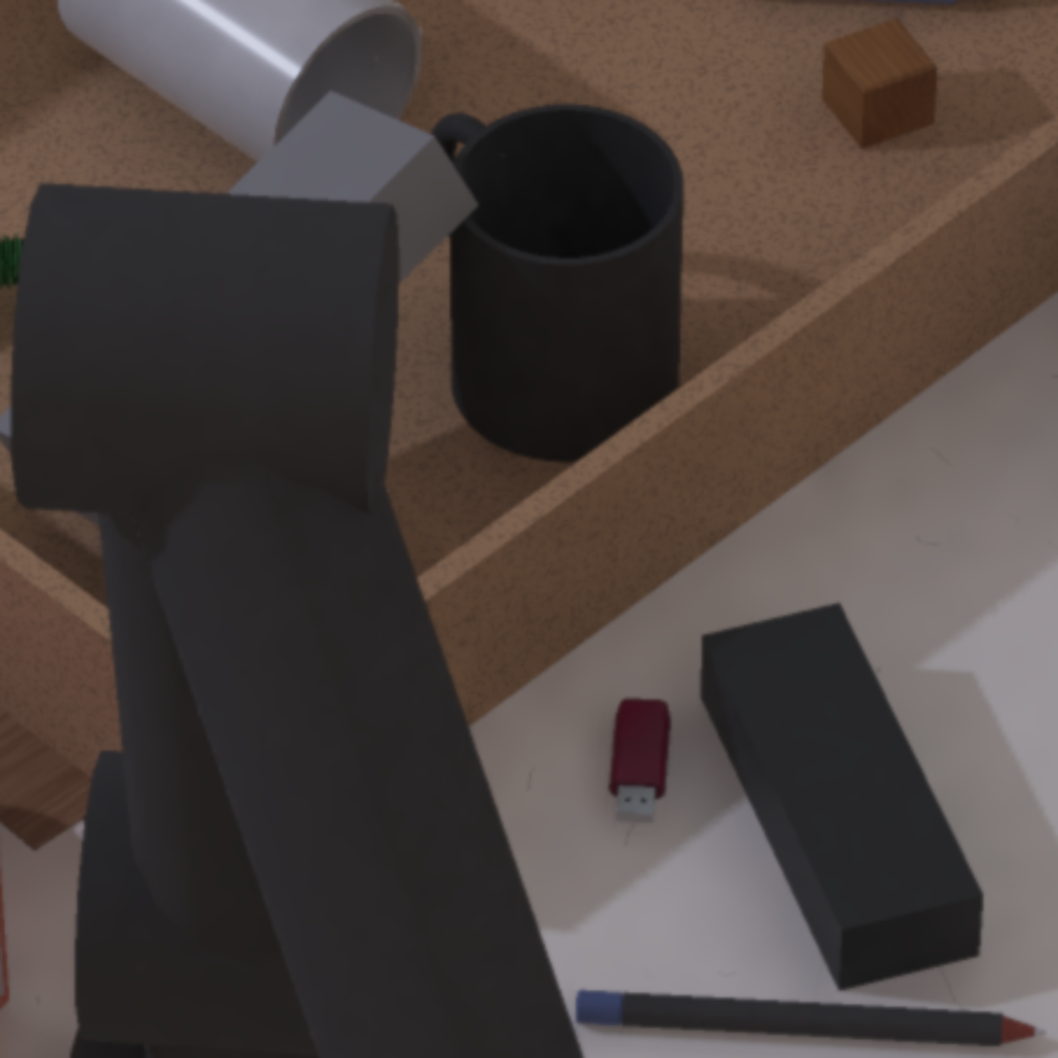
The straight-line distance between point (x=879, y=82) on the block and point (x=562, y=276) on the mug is 0.2 meters.
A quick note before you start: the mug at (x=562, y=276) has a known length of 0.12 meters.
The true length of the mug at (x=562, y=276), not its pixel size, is 0.12 meters.
